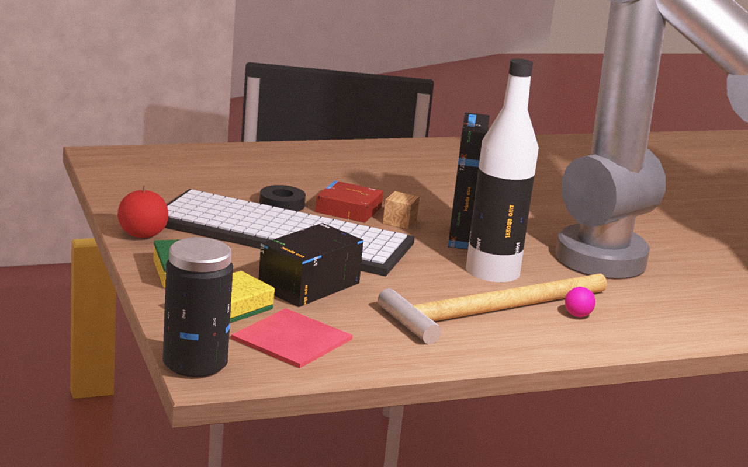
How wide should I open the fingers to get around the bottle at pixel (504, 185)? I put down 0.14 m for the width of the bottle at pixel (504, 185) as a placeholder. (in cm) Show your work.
Depth: about 178.8 cm
Endpoints: (479, 166), (534, 174)
Size in the image = sqrt((534 - 479)^2 + (174 - 166)^2) = 56 px
Focal length: about 1340 px
Real size = depth * size in the image / focal length = 178.8 * 56 / 1340 = 7.5 cm
